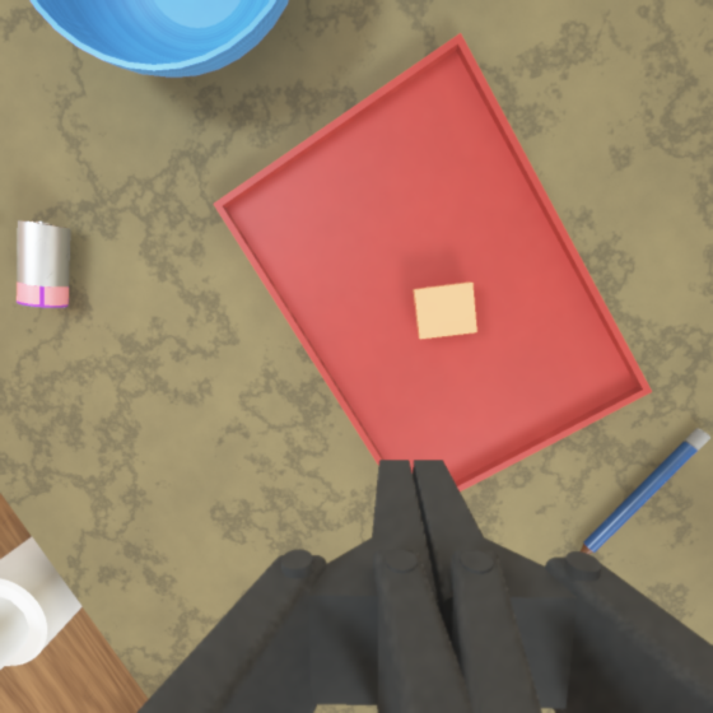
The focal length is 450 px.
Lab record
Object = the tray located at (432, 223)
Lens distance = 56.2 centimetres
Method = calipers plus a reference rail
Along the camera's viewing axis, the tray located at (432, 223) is 56.2 centimetres out.
